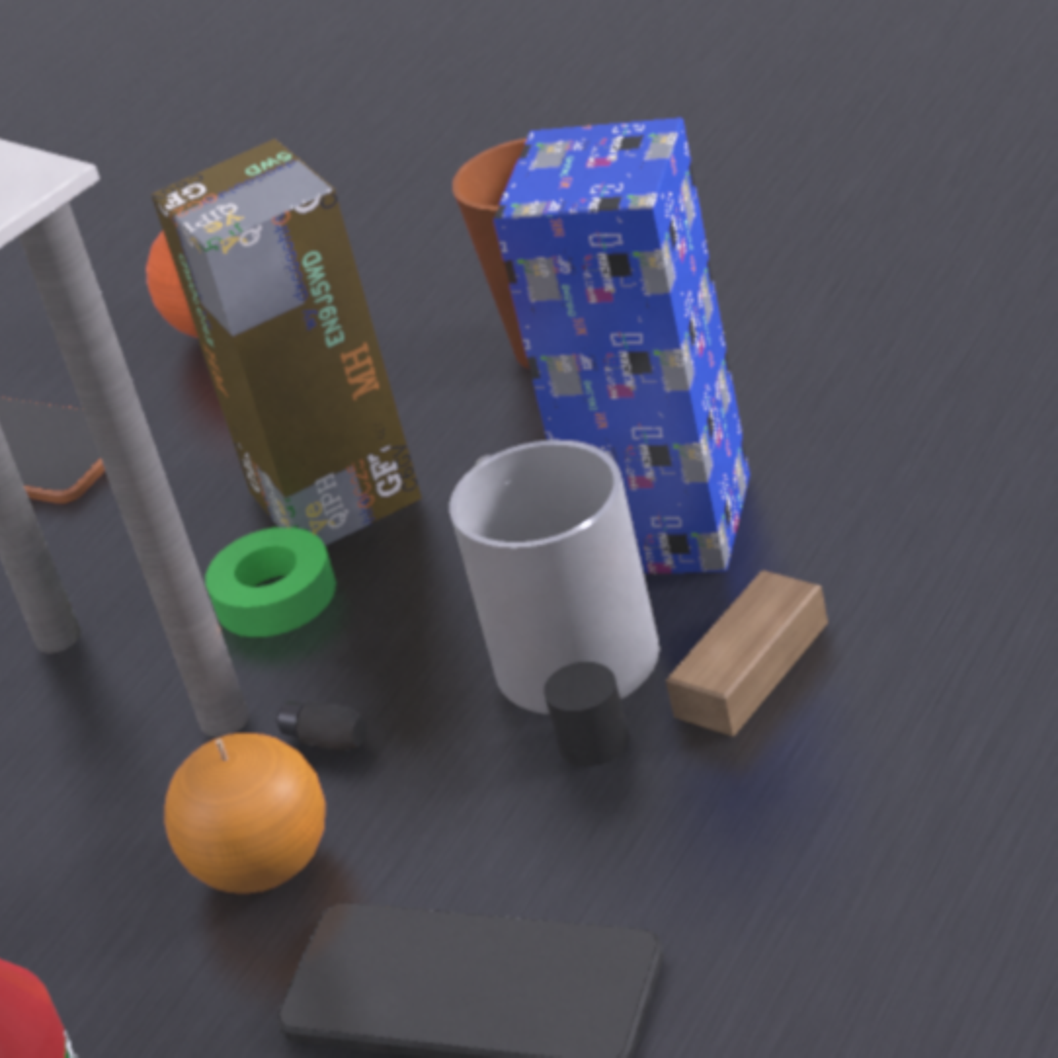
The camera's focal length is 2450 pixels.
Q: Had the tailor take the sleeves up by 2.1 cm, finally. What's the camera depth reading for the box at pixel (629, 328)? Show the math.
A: True span ≈ 21.2 cm
Edge pixels: (580, 128), (664, 573)
Span in pixels = √((664 − 580)² + (573 − 128)²) = 453 px
Depth = focal length × true span ÷ span in pixels = 2450 × 21.2 ÷ 453 = 114.7 cm
